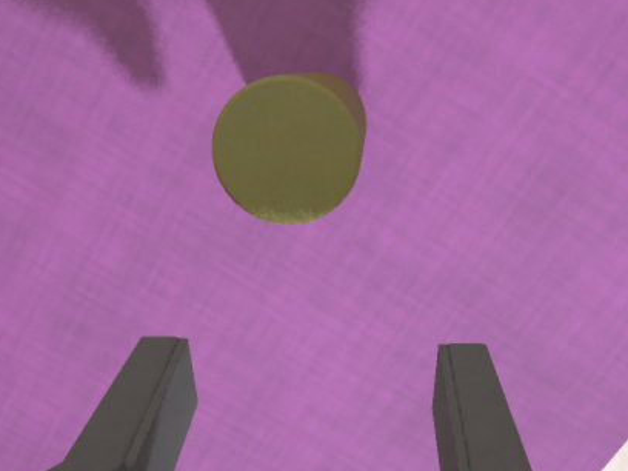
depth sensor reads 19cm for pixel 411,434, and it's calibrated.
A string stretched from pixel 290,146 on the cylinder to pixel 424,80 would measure 7cm.
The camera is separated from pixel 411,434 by 19cm.
